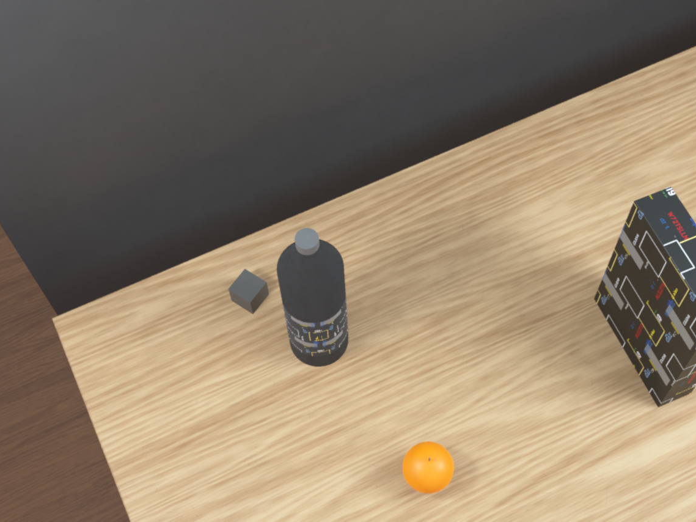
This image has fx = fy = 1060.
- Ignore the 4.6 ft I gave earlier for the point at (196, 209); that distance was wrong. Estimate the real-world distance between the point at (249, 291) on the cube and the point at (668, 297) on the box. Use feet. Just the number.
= 2
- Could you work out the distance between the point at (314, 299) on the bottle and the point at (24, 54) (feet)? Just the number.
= 1.5
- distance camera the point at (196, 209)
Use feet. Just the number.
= 5.8
